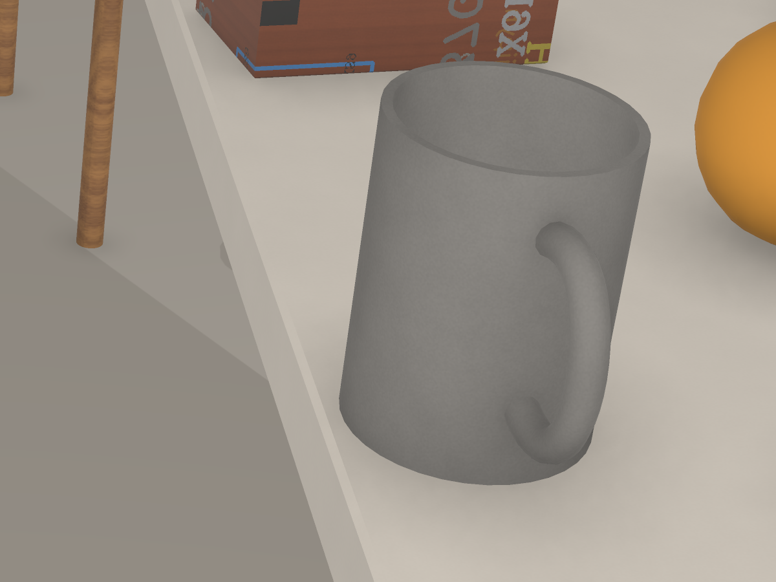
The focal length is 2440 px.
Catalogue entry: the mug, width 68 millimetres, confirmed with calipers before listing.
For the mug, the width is 68 millimetres.
